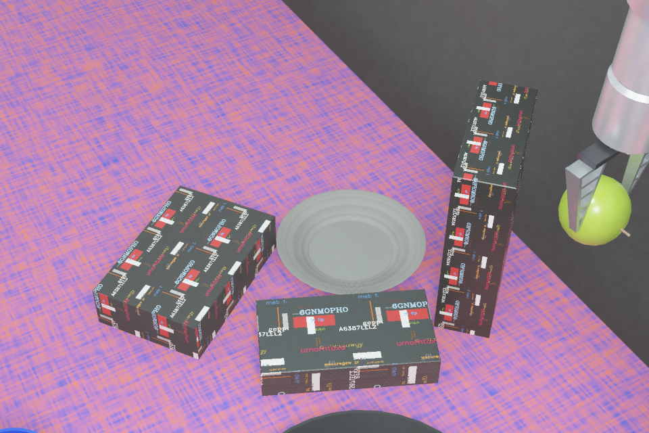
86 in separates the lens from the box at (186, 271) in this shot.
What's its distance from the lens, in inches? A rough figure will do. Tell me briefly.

Using the given value, 86 in.

